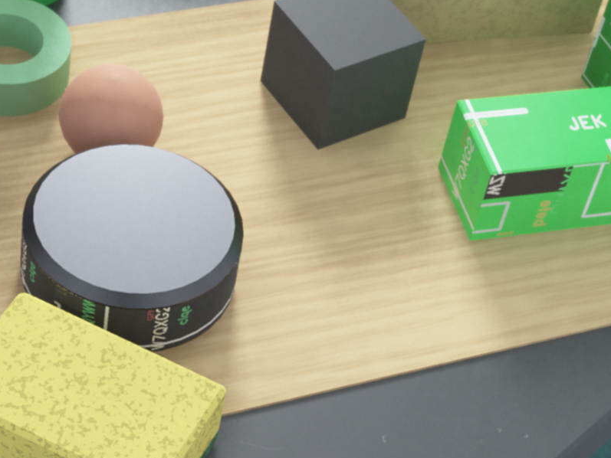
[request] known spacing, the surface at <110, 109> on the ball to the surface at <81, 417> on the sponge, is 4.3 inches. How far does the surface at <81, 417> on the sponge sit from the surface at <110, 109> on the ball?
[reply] 4.3 inches
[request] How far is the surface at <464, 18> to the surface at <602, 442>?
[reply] about 6.3 inches
